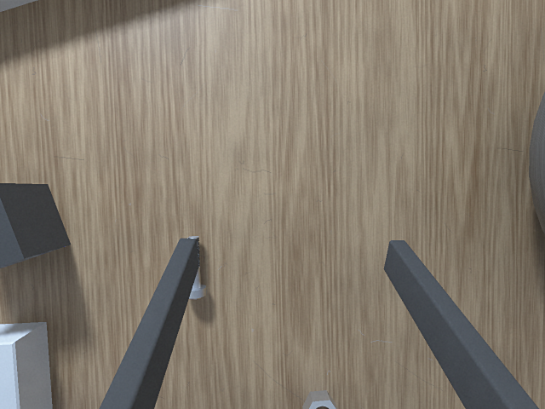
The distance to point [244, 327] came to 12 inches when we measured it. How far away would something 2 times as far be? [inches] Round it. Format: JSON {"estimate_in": 24}
